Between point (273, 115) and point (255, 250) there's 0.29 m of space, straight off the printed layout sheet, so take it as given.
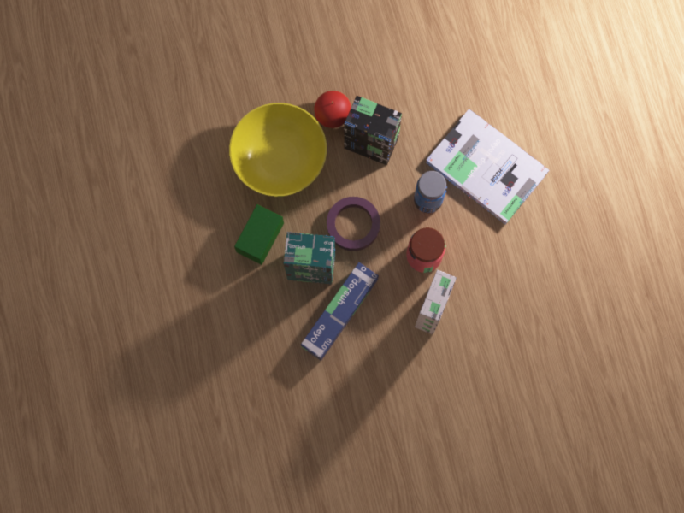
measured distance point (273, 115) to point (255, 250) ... 0.29 m
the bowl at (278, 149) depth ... 2.48 m
